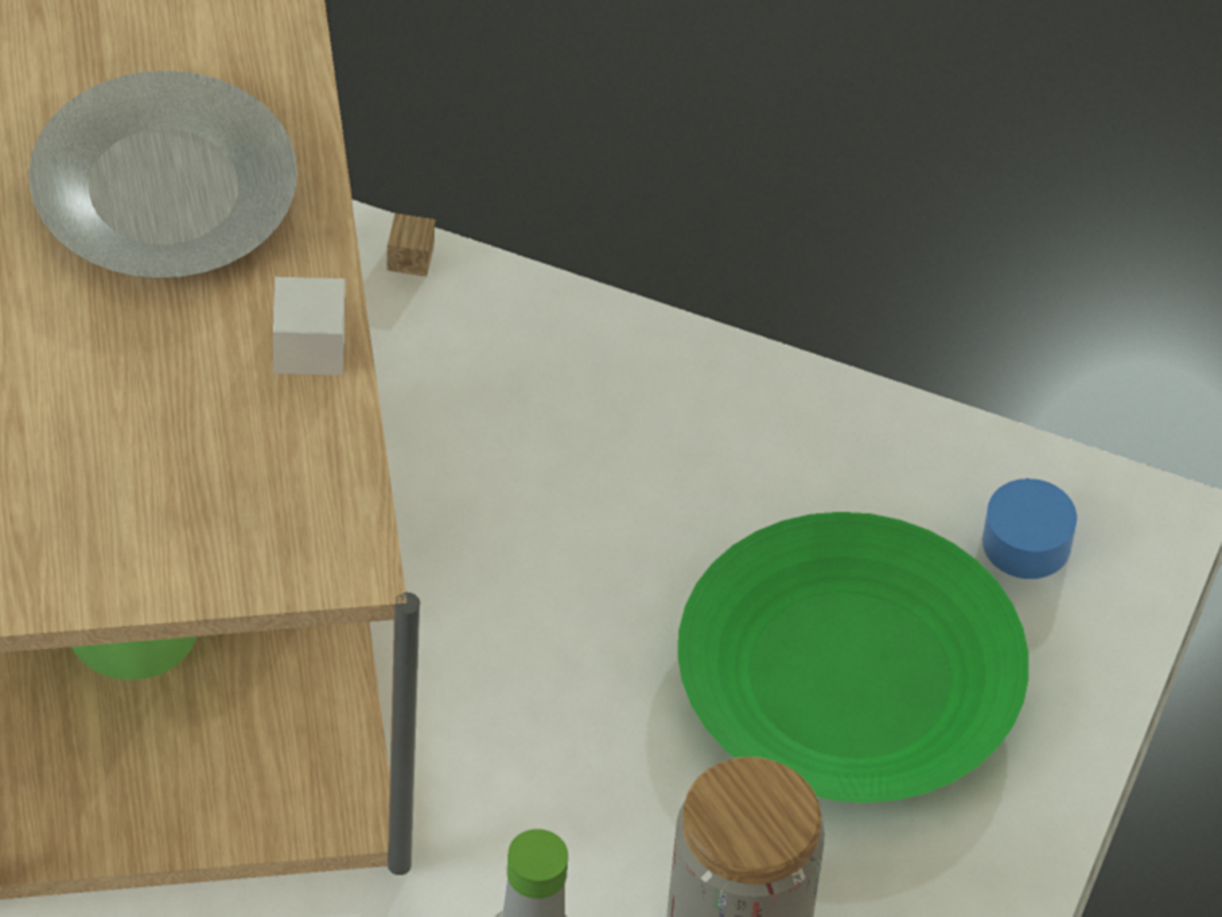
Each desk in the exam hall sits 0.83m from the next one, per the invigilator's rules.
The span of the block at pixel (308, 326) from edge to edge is 0.04m.
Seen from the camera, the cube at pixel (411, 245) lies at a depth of 3.22m.
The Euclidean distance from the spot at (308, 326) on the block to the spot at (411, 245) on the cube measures 0.38m.
